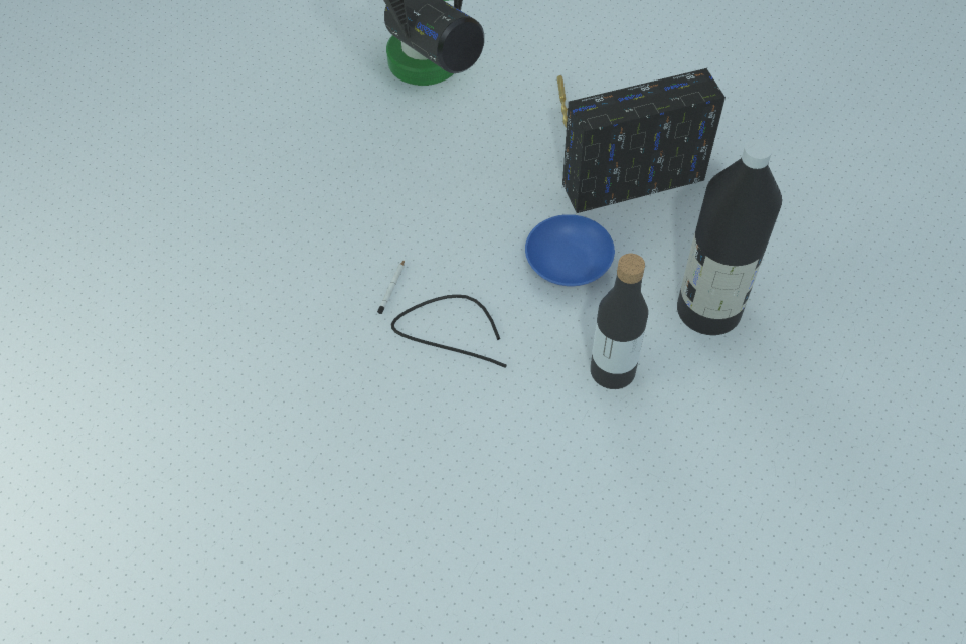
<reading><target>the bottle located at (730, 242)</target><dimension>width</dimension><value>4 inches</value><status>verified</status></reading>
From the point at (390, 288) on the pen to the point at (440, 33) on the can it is 19 inches.
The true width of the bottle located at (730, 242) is 4 inches.
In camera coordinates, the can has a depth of 52 inches.
